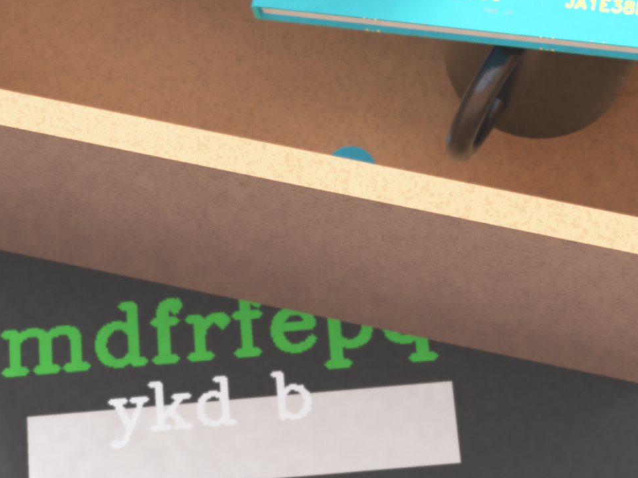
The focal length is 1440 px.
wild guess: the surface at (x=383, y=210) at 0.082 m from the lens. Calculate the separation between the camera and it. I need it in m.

0.411

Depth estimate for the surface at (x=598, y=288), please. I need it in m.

0.441

